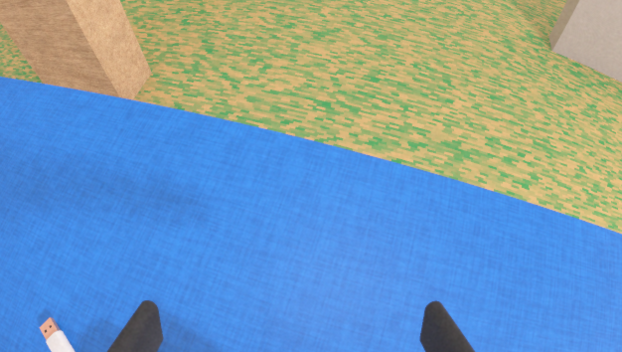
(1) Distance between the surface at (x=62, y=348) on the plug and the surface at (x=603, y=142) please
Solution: 175.7 centimetres
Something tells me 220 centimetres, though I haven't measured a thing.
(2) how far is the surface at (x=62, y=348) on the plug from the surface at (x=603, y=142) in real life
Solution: Roughly 175.7 centimetres in a straight line.
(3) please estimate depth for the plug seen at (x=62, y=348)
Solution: The plug seen at (x=62, y=348) sits about 18.5 centimetres away.
